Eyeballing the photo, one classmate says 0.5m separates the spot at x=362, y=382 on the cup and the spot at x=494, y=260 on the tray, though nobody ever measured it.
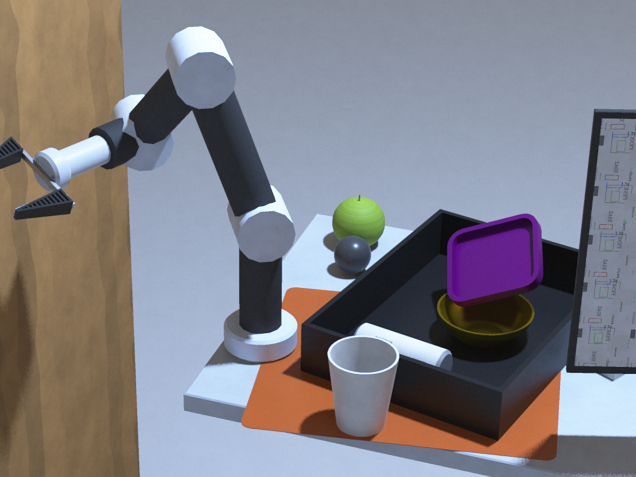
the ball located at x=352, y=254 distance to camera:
2.5m
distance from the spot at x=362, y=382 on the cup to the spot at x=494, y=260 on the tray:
0.4m
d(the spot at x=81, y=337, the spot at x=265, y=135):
2.1m
